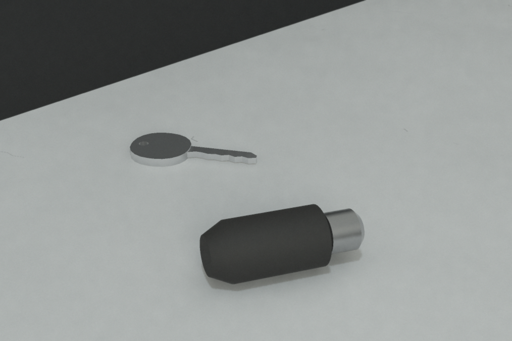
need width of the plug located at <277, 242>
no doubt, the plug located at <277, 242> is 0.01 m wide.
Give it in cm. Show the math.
True span ≈ 1.0 cm, as given
So the width is 1.0 cm.
